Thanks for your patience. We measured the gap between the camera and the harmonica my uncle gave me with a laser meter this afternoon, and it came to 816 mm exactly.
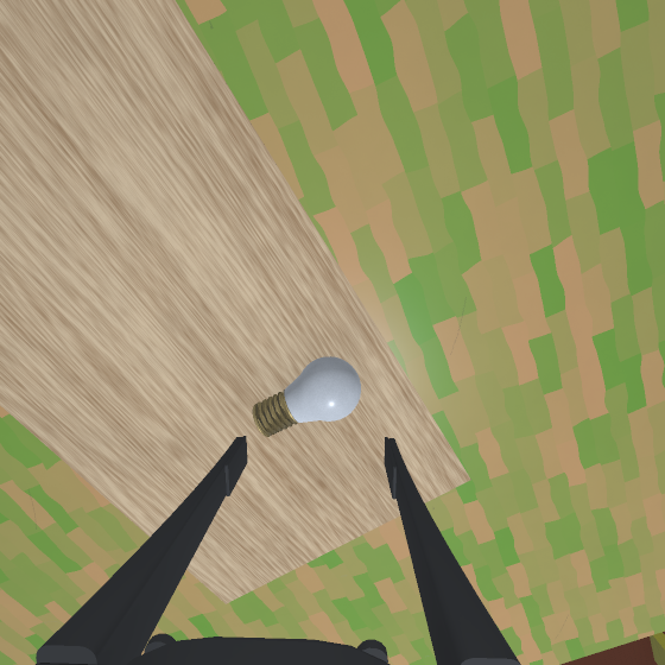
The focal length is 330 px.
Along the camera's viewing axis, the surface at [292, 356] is 243 mm out.
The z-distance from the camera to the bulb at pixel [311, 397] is 209 mm.
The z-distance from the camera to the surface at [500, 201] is 215 mm.
